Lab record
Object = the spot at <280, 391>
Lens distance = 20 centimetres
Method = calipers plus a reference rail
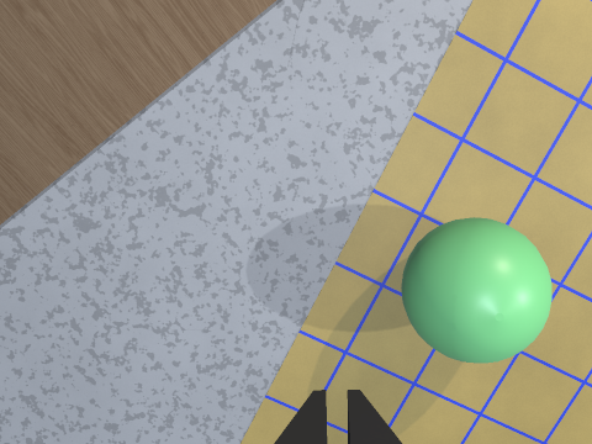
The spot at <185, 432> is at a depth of 20.6 centimetres.
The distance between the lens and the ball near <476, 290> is 14 centimetres.
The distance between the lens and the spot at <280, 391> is 20 centimetres.
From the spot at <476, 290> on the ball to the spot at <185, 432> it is 13.4 centimetres.
